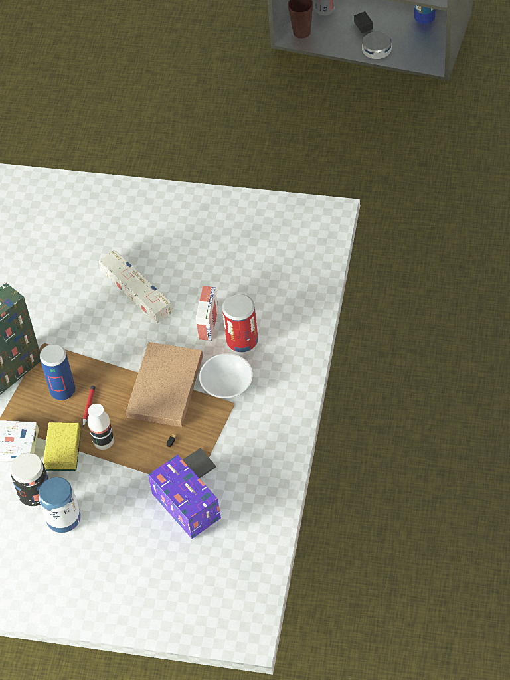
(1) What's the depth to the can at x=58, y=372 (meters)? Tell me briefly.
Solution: Depth: 3.43 m.
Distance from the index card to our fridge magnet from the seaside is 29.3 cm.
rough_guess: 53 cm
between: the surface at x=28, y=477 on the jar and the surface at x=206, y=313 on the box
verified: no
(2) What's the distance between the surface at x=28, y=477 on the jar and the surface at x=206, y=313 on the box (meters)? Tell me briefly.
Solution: Straight line: 0.52 m.
